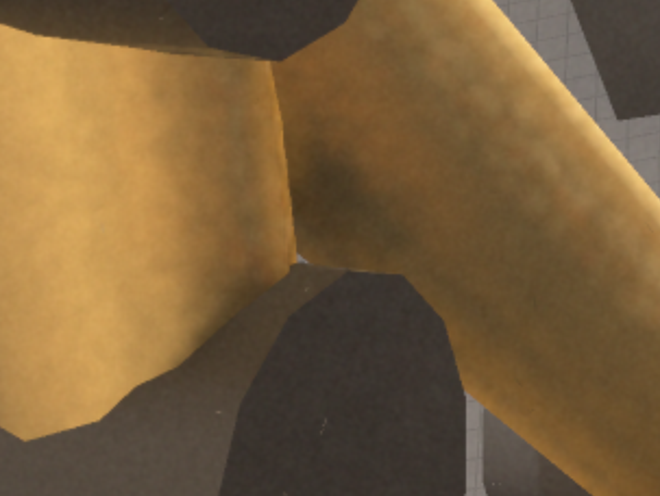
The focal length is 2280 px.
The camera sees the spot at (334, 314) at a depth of 0.44 m.
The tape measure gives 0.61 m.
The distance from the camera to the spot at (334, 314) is 0.61 m.
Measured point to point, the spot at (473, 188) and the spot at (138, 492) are 0.16 m apart.
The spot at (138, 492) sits 0.59 m from the camera.
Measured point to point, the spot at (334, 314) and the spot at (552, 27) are 0.79 m apart.
